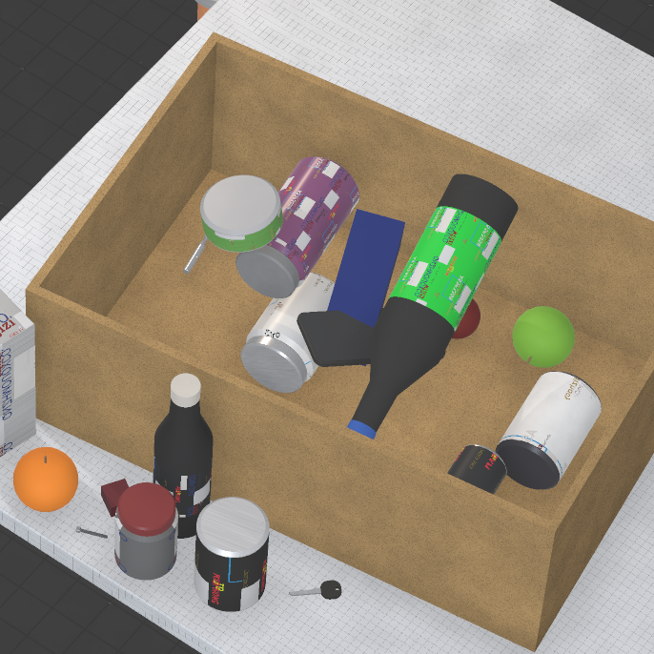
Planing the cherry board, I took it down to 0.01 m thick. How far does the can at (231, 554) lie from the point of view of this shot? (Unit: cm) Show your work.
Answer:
True size ~ 7.2 cm
Opposite edges: (195, 552), (267, 556)
Apparent size = sqrt((267 - 195)**2 + (556 - 552)**2) = 72 px
Focal length ~ 4120 px
Depth = focal length * true size / apparent size = 4120 * 7.2 / 72 = 412.0 cm
